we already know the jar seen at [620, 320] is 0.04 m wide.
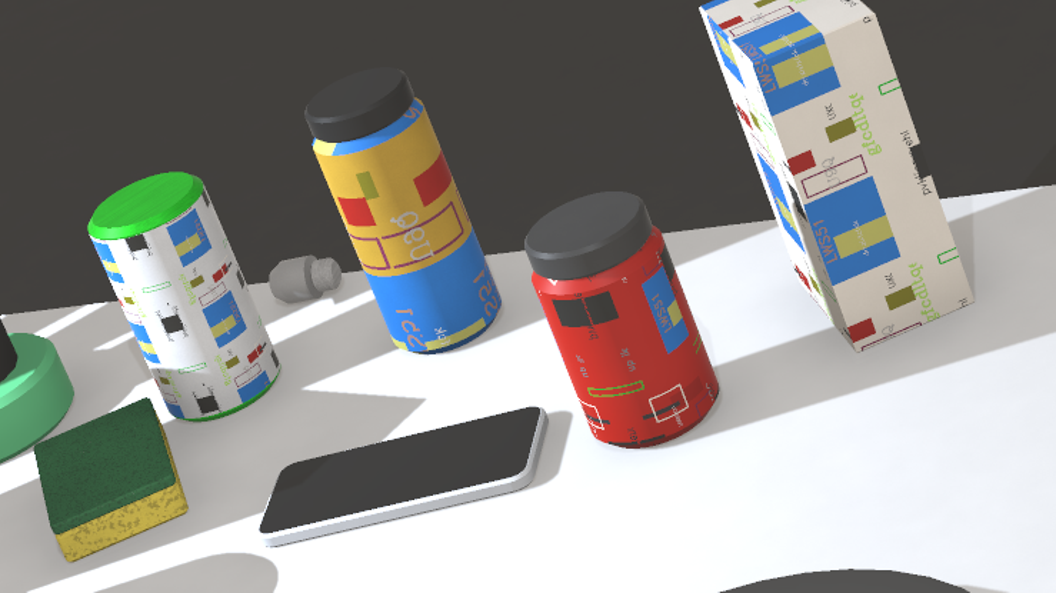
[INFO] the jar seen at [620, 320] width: 0.04 m
